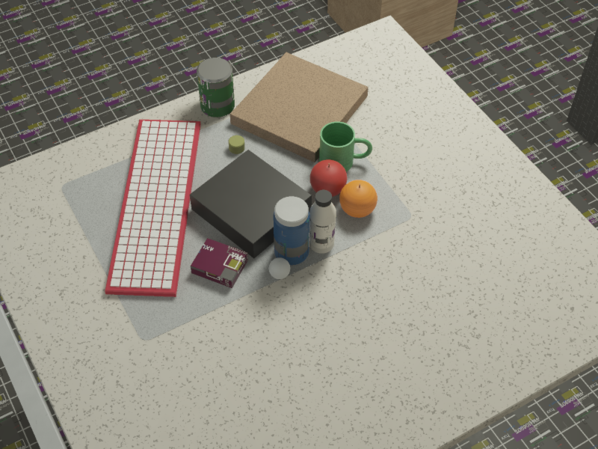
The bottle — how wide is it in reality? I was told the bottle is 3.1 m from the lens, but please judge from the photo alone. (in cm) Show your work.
Distance ≈ 171.0 cm
Opposite edges: (309, 221), (334, 222)
Apparent span = √((334 − 309)² + (222 − 221)²) = 25 px
Focal length ≈ 930 px
Real span = distance × apparent span / focal length = 171.0 × 25 / 930 = 4.6 cm
